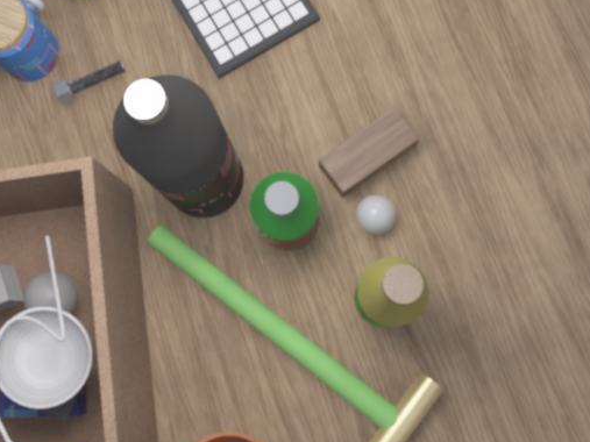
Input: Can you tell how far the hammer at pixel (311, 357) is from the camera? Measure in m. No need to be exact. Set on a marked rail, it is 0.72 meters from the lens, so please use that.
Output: 0.72 meters from the camera.
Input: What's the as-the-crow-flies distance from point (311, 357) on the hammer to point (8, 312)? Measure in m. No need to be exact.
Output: Straight line: 0.28 meters.
